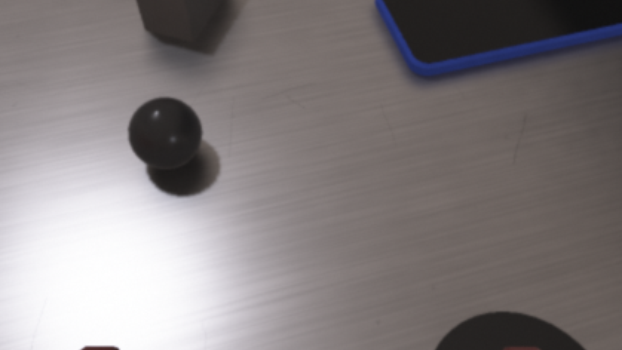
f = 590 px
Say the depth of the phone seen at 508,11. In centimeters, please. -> 31.2 centimetres
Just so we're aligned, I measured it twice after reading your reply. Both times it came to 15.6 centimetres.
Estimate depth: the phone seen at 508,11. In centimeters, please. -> 15.6 centimetres
